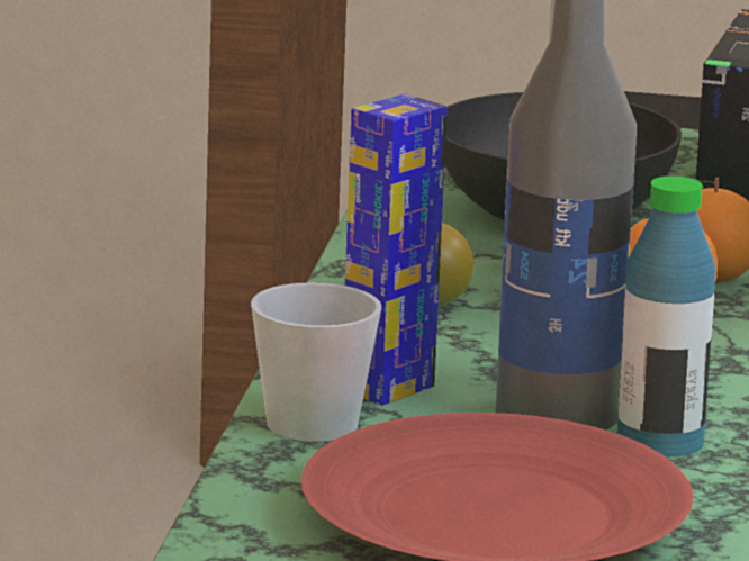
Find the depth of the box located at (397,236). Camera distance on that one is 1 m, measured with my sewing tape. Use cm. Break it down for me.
Depth ≈ 100.0 cm, as given
So the depth is 100.0 cm.
